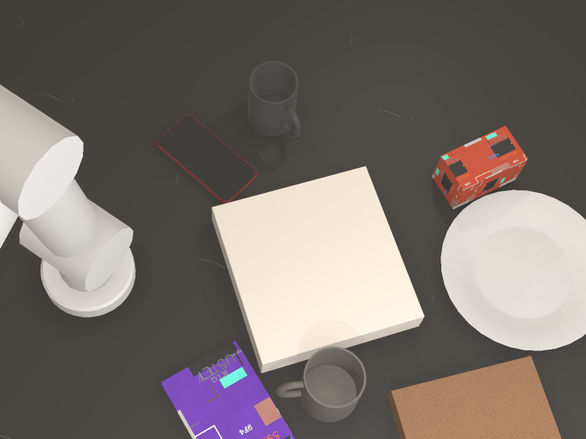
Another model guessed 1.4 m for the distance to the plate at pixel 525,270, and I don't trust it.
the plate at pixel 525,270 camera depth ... 1.55 m.
